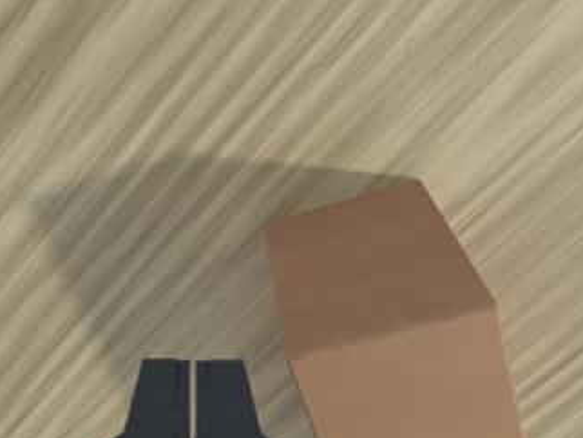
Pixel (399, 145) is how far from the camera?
193 mm.
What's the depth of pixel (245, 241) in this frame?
203 mm.
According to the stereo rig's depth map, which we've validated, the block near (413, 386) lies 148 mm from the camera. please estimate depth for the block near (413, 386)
148 mm.
